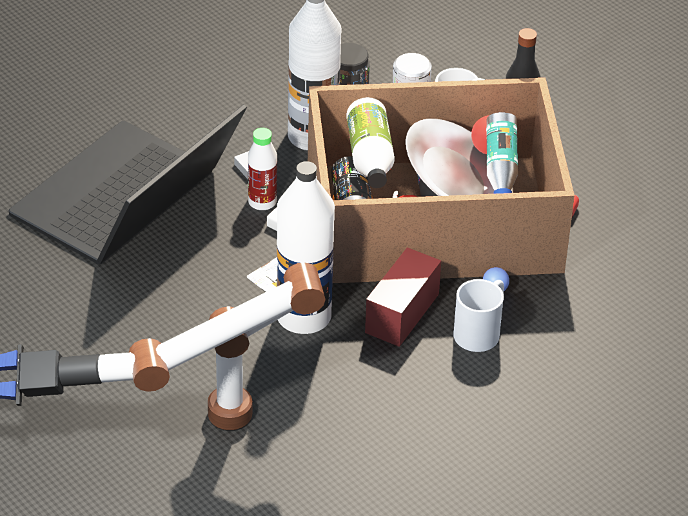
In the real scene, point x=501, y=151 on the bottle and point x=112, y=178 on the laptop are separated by 0.7 meters, point to point.
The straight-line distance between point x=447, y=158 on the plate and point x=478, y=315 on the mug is 0.4 meters.
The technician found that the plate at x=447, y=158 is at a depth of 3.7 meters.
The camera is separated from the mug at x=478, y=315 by 3.5 meters.
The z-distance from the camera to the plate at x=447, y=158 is 3.7 meters.
